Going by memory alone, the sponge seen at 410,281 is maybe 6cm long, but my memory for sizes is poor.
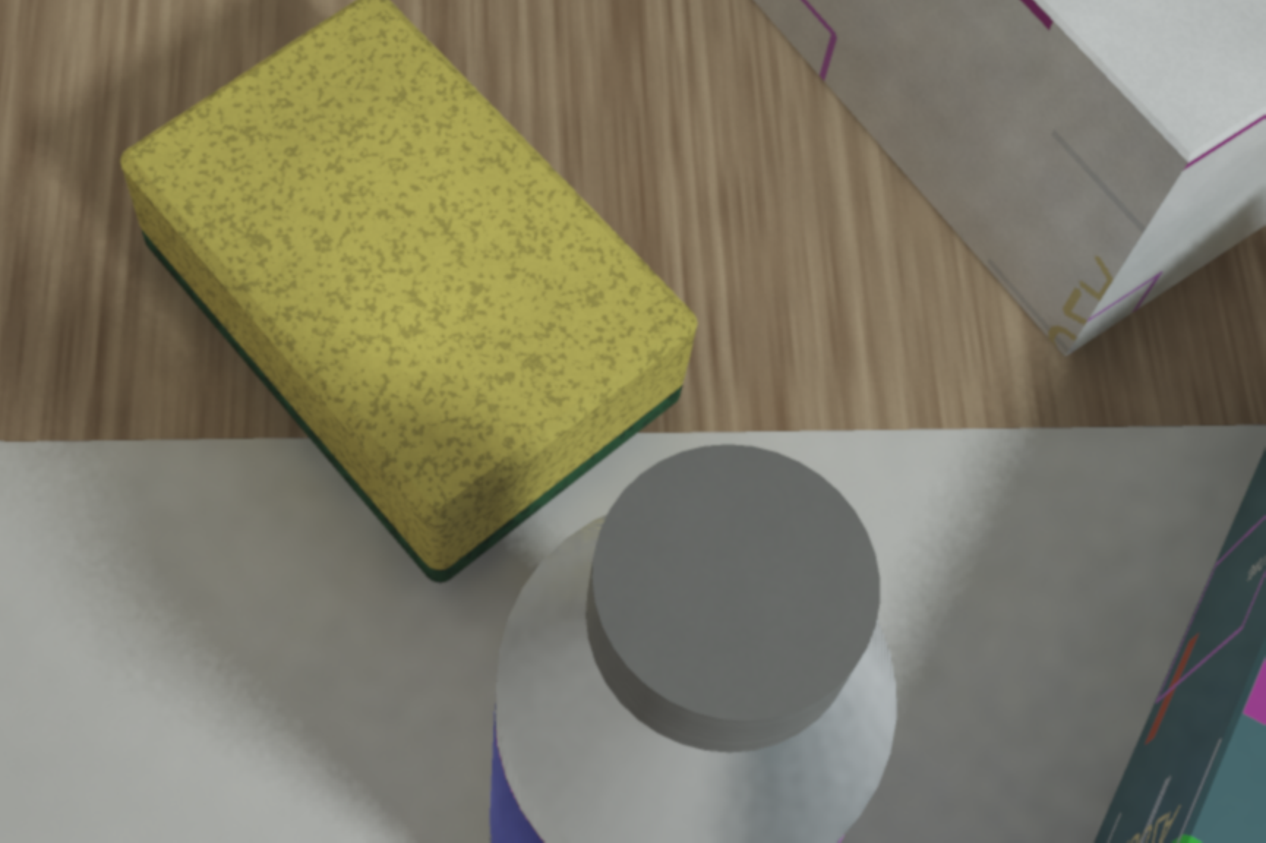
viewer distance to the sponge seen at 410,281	33cm
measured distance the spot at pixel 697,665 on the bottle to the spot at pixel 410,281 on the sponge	14cm
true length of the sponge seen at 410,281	9cm
